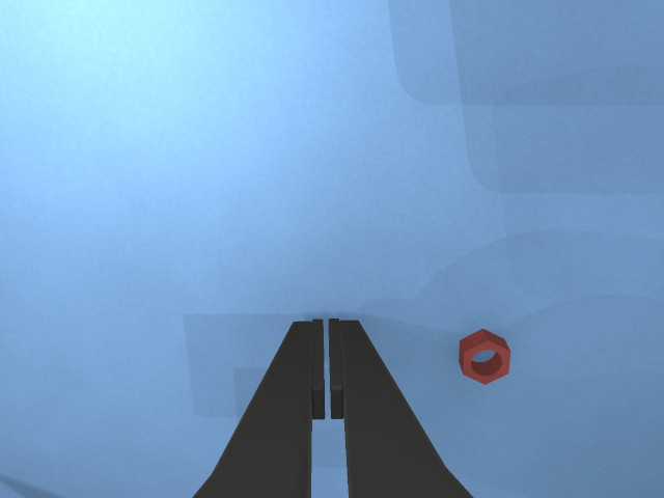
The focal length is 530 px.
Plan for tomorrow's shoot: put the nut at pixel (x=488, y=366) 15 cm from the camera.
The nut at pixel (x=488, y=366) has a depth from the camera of 11.6 cm.
